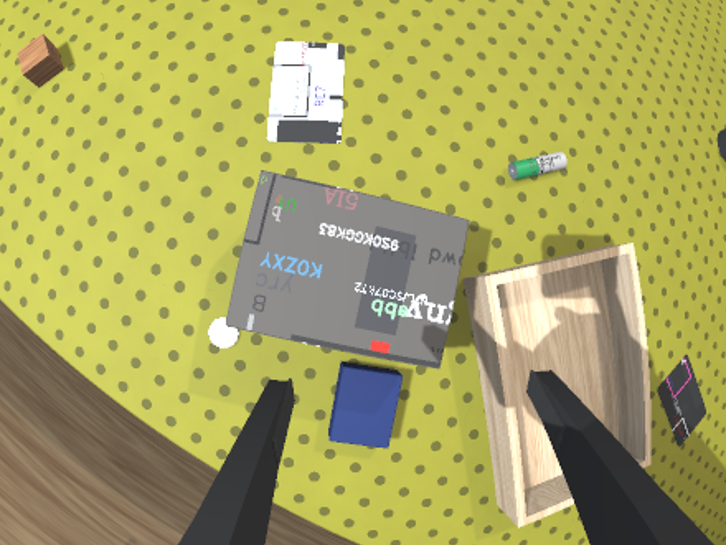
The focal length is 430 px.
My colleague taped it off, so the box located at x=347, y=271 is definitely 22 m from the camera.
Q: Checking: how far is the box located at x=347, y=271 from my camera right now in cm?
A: It looks closer to 22 cm, so I'd double-check that 22 m.
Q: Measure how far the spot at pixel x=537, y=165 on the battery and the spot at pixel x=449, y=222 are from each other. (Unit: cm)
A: 12.9 cm
